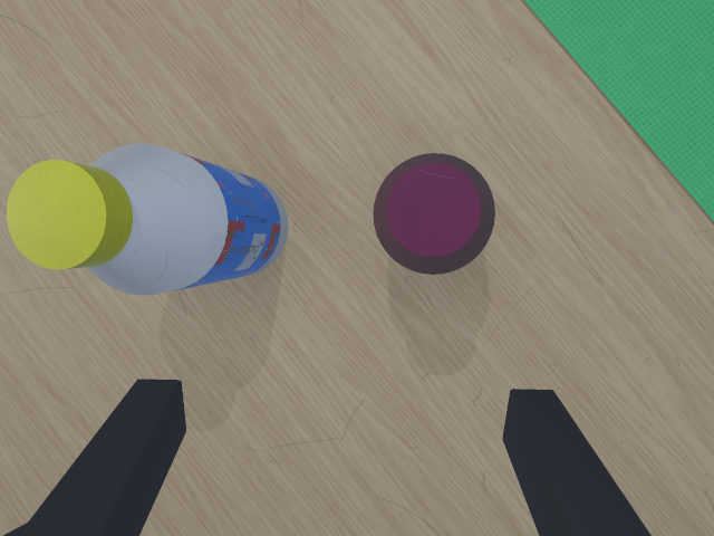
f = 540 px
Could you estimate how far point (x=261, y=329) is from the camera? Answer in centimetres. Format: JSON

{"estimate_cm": 29}

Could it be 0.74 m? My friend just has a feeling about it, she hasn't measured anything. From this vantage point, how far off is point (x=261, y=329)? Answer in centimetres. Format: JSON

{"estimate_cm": 29}

